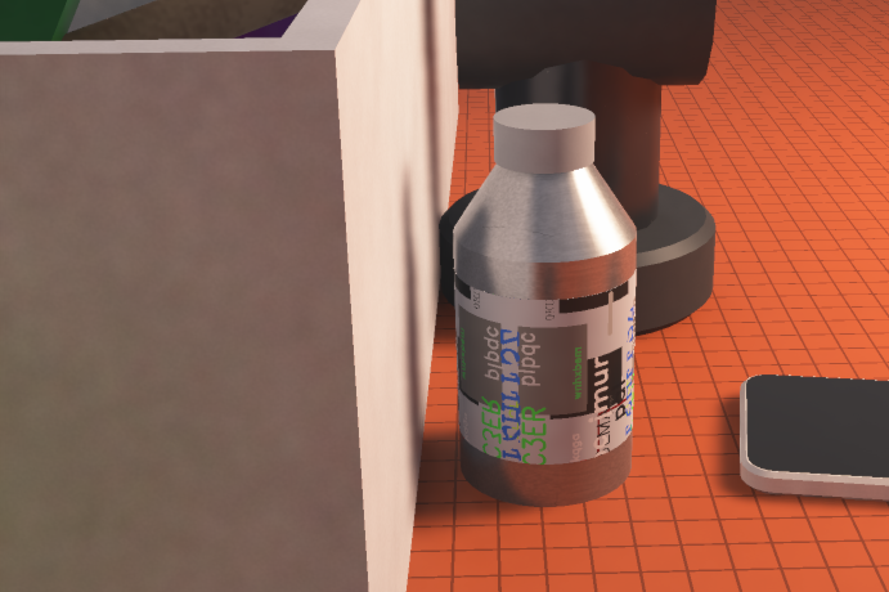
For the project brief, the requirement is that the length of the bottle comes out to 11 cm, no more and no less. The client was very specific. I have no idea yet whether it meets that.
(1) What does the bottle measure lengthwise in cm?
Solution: approximately 12.3 cm
